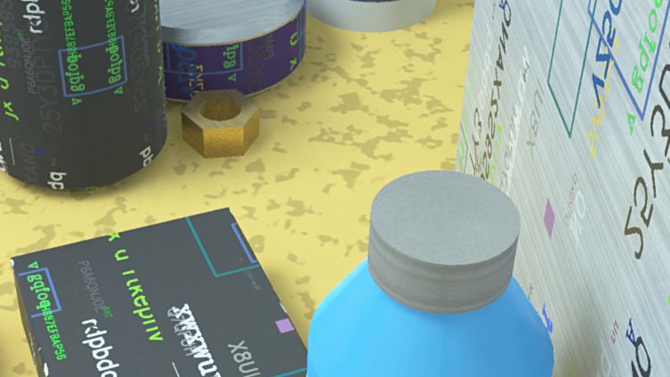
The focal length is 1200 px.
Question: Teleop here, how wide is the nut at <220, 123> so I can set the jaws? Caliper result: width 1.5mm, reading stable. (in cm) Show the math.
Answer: 1.5mm can't be right, so I'll go by the picture.
Depth: about 45.3 cm
Edges: (181, 126), (258, 121)
Size in the image = sqrt((258 - 181)^2 + (126 - 121)^2) = 77 px
True size = depth * size in the image / focal length = 45.3 * 77 / 1200 = 2.9 cm
